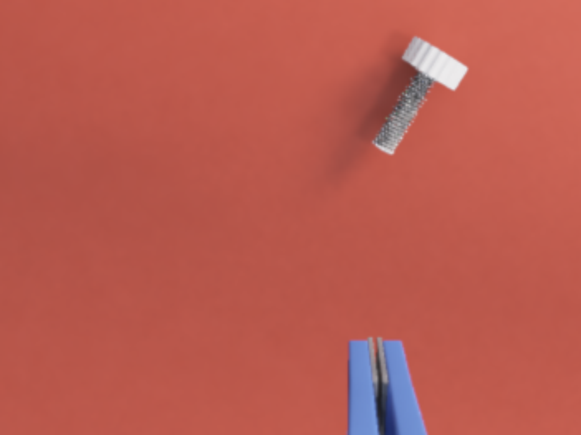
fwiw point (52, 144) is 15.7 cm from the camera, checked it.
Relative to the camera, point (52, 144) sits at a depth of 15.7 cm.
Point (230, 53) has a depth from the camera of 14.6 cm.
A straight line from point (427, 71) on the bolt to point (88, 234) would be 9.9 cm long.
